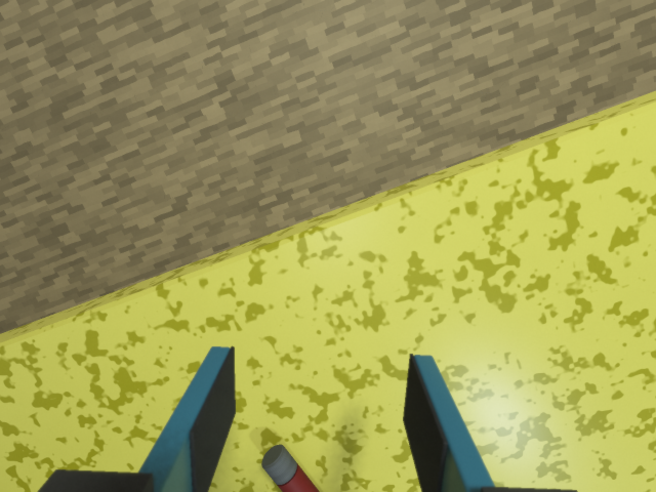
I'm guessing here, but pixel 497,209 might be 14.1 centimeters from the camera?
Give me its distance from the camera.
16.6 centimeters
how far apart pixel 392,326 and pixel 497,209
6.9 centimeters
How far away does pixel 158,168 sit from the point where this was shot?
79.9 centimeters
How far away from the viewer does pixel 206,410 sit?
8.6 centimeters
